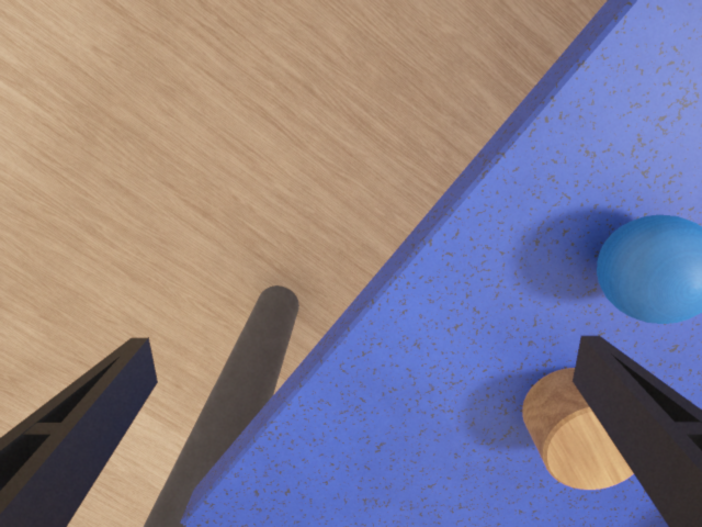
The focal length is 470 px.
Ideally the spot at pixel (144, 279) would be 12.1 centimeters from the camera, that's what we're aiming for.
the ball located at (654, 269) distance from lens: 17.8 centimeters.
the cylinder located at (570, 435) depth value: 21.3 centimeters.
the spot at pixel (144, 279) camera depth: 100.8 centimeters.
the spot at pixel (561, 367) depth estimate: 23.9 centimeters.
